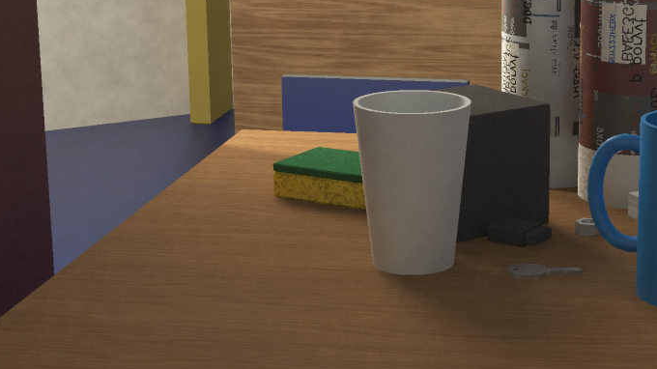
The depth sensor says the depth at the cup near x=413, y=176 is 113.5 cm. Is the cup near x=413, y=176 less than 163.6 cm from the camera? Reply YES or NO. YES
